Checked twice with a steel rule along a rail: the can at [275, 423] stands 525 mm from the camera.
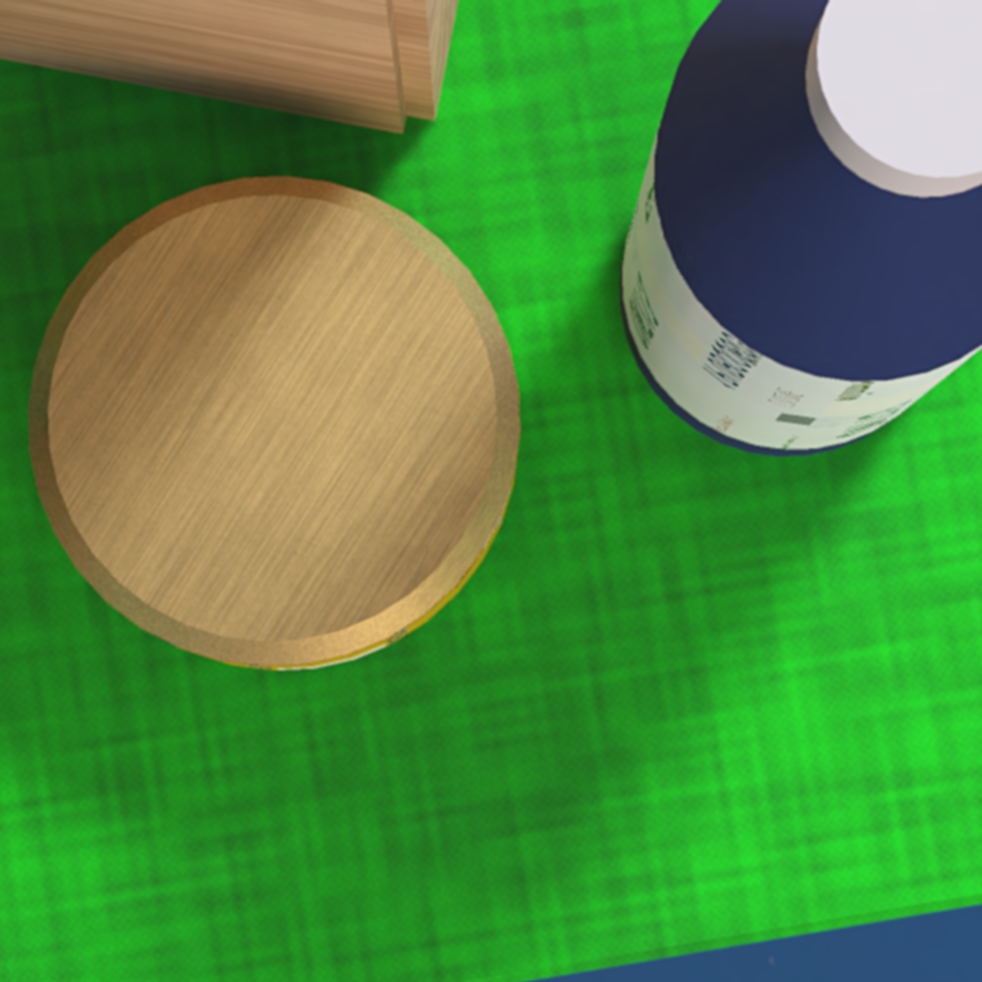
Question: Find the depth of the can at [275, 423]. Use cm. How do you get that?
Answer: Distance ≈ 52.5 cm (as stated)
There's nothing to calculate: the depth is 52.5 cm.
